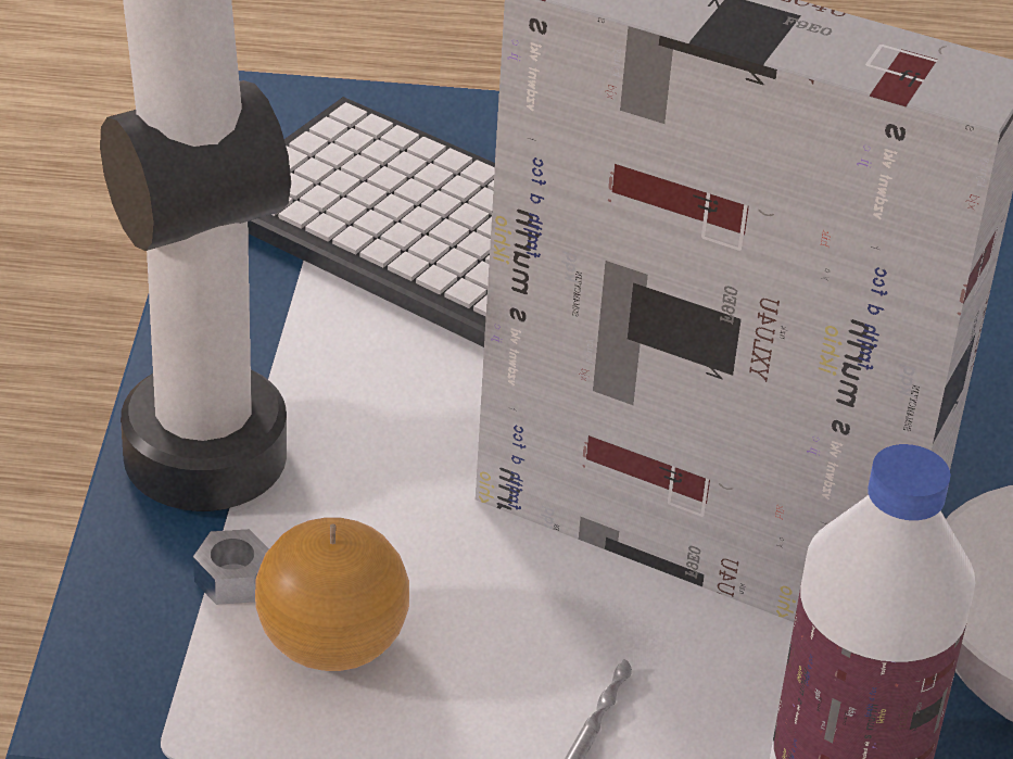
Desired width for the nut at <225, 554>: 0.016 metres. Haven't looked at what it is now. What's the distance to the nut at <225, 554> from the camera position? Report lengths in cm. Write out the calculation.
True span: about 3.1 cm
Edge pixels: (193, 569), (259, 565)
Span in pixels = sqrt((259 - 193)^2 + (569 - 565)^2) = 66 px
Focal length: about 2420 px
Distance from the camera = focal length * true span / span in pixels = 2420 * 3.1 / 66 = 113.7 cm
